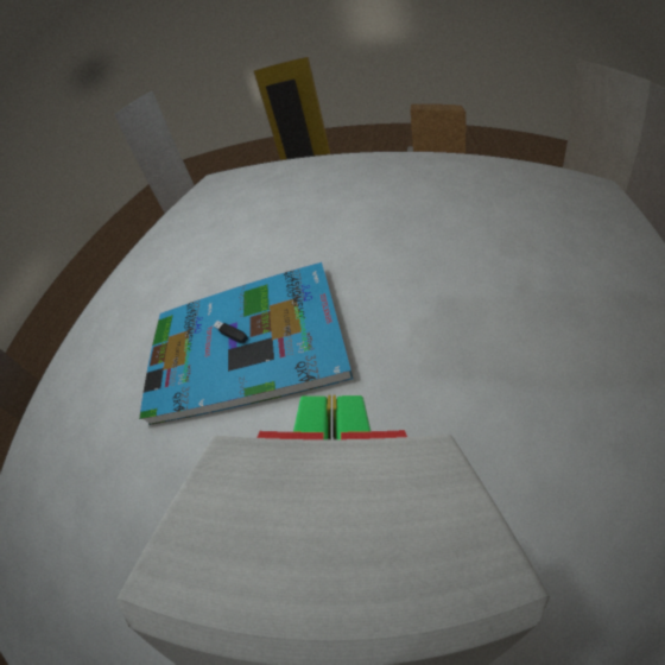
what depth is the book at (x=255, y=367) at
11.9 inches
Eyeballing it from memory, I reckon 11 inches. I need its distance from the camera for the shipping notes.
11.9 inches
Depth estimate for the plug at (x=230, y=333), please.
12.8 inches
